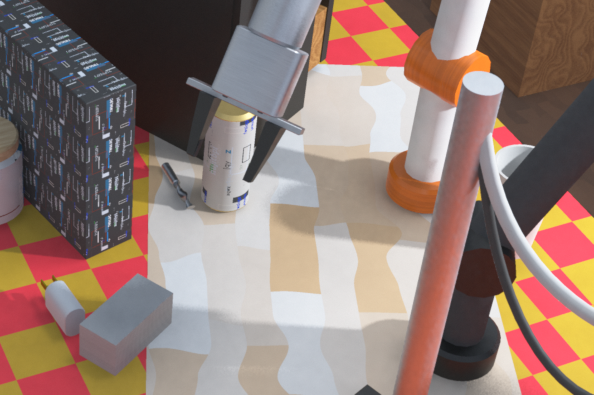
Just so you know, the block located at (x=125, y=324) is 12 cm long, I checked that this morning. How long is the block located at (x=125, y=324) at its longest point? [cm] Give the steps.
Actual size = 12.0 cm (from the question)
So the length is 12.0 cm.
